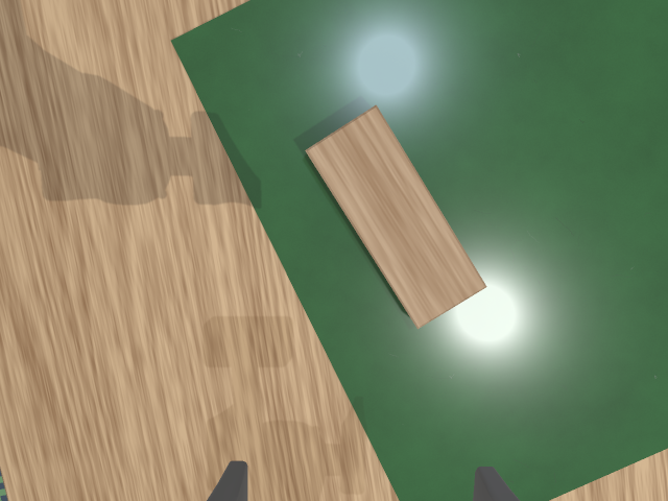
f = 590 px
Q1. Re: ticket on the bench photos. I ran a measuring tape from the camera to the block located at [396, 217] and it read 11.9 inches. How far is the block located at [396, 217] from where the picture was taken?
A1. 11.9 inches.

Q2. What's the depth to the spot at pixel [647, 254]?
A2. Roughly 12.9 inches.

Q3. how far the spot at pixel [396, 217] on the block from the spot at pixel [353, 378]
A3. Roughly 3.8 inches.

